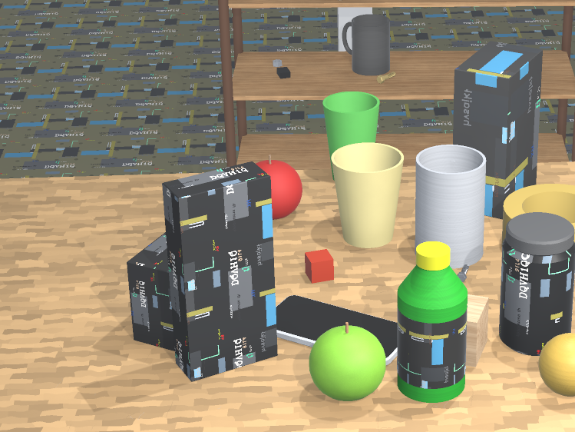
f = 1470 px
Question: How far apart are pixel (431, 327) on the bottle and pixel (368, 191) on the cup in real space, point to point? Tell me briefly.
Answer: Around 0.29 meters, point to point.

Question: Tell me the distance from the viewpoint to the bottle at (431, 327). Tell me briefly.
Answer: 1.28 meters or so.

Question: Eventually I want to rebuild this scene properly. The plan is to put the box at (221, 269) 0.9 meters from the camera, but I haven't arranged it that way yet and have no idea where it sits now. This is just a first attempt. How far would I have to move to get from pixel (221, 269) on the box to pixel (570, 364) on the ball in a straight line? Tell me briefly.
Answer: About 0.32 meters.

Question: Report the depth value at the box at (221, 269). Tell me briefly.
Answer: The camera is 1.32 meters from the box at (221, 269).

